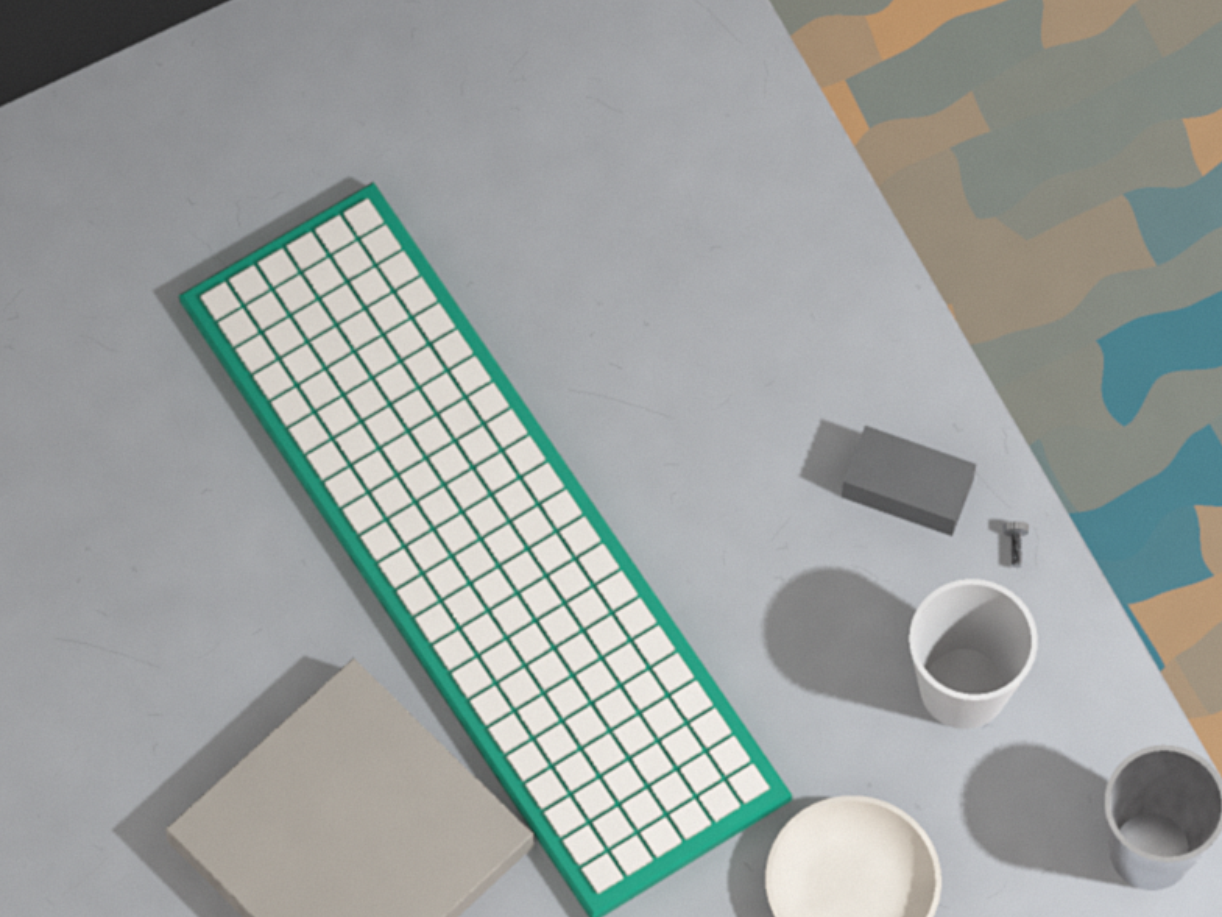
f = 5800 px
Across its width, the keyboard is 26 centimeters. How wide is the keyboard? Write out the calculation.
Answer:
Actual span ≈ 26.0 cm, as given
So the width is 26.0 cm.
